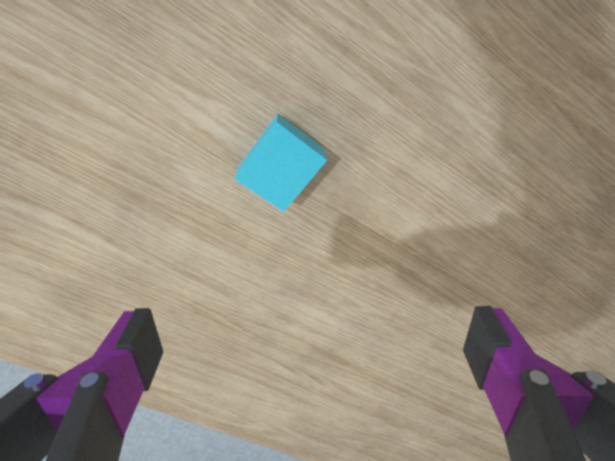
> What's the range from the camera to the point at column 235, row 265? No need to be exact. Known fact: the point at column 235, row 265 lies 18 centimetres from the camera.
18 centimetres
